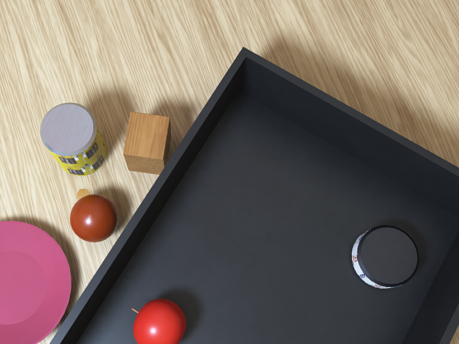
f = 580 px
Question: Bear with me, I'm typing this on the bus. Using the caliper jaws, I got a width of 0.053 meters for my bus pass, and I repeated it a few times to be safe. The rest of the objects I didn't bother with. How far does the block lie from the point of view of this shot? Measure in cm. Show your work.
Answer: Physical size ≈ 5.9 cm
Edges: (126, 140), (169, 146)
Size in pixels = sqrt((169 - 126)^2 + (146 - 140)^2) = 43 px
Distance = focal length * physical size / size in pixels = 580 * 5.9 / 43 = 79.6 cm
